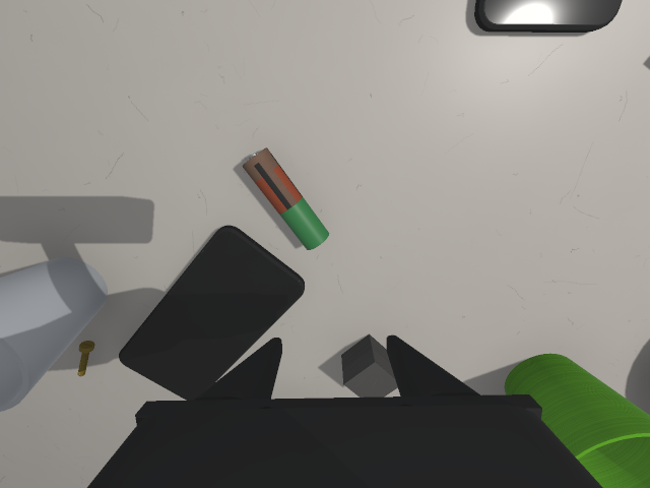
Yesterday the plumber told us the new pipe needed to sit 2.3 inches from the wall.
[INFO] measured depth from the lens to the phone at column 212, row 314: 8.7 inches
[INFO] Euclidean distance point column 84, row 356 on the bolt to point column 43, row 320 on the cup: 3.6 inches
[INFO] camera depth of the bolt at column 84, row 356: 9.3 inches
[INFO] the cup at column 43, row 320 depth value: 6.5 inches
